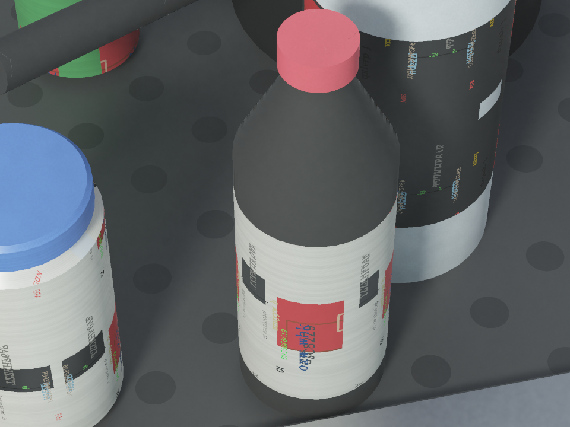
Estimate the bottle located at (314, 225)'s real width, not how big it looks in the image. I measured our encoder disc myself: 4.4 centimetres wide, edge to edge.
Something like 6.3 centimetres.

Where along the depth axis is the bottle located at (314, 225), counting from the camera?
Close to 67.6 centimetres.

